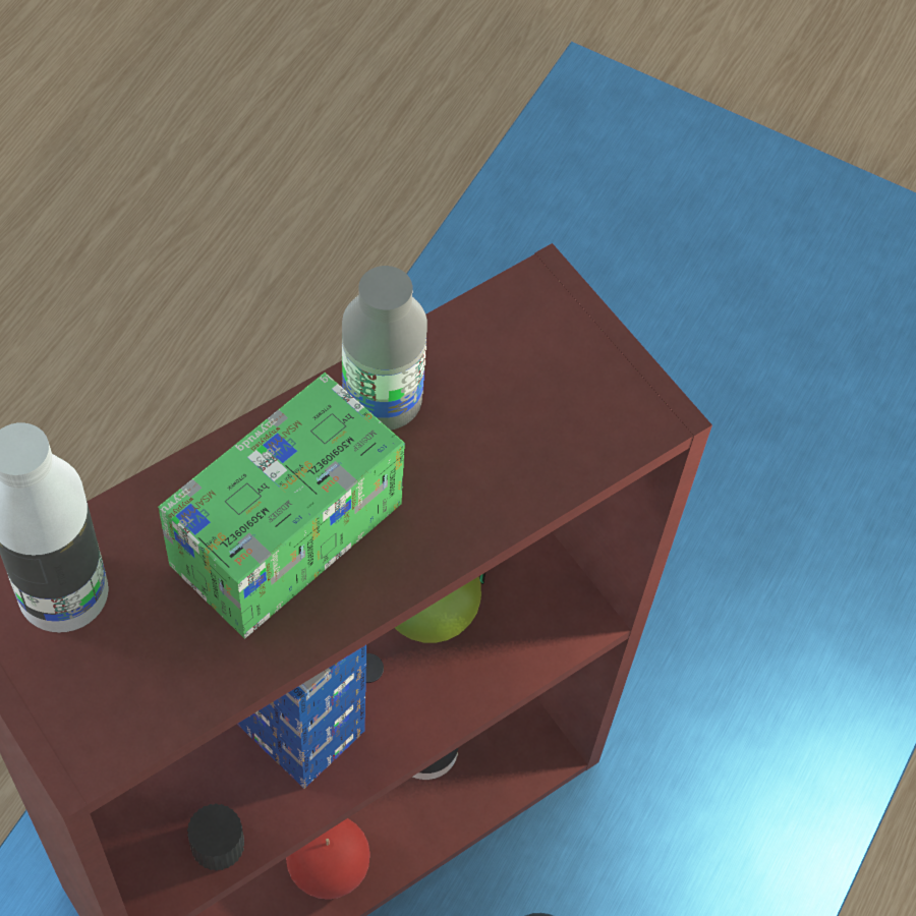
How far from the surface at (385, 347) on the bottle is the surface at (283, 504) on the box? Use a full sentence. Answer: The surface at (283, 504) on the box and the surface at (385, 347) on the bottle are 10.9 centimetres apart.
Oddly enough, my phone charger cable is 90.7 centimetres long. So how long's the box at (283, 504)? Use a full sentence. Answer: The true length of the box at (283, 504), not its pixel size, is 14.1 centimetres.
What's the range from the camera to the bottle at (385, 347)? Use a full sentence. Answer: Seen from the camera, the bottle at (385, 347) lies at a depth of 102.7 centimetres.
